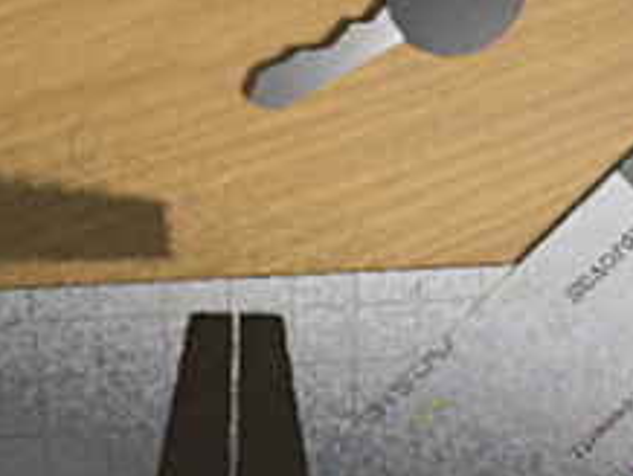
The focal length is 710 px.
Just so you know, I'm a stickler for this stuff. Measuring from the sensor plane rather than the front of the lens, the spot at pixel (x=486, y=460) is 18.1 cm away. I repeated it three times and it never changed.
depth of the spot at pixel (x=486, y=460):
18.1 cm
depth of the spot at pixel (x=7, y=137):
13.4 cm
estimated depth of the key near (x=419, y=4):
13.3 cm
